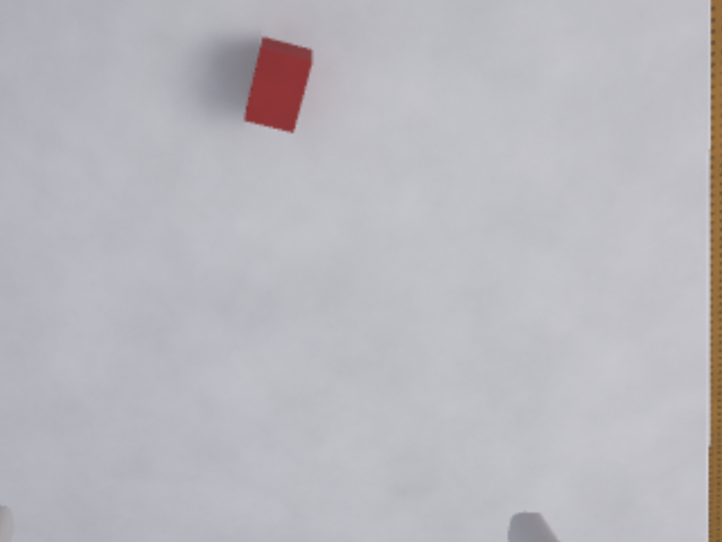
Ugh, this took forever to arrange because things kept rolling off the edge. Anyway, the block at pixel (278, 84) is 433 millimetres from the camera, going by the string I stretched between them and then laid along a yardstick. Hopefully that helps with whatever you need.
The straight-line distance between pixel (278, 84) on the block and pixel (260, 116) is 20 millimetres.
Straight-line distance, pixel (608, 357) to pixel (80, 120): 373 millimetres.
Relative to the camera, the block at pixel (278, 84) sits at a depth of 433 millimetres.
